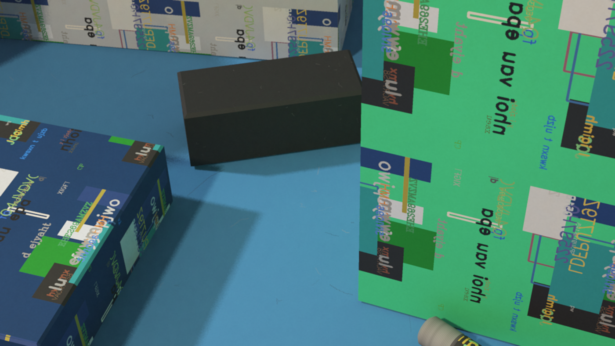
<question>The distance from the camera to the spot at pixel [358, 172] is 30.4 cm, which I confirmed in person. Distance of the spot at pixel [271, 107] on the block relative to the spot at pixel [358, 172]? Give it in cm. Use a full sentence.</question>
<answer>Measured in 3D, the distance from the spot at pixel [271, 107] on the block to the spot at pixel [358, 172] is 3.4 cm.</answer>
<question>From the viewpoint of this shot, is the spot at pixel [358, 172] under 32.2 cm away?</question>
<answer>Yes</answer>
